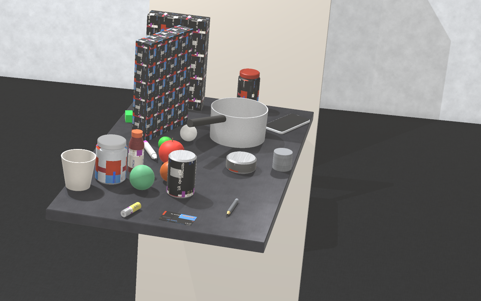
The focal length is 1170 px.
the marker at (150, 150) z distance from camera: 10.8 feet
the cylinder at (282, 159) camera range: 10.7 feet
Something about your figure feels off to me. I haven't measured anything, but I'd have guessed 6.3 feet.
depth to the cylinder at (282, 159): 10.7 feet
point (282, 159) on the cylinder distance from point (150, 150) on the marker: 1.2 feet
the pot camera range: 11.1 feet
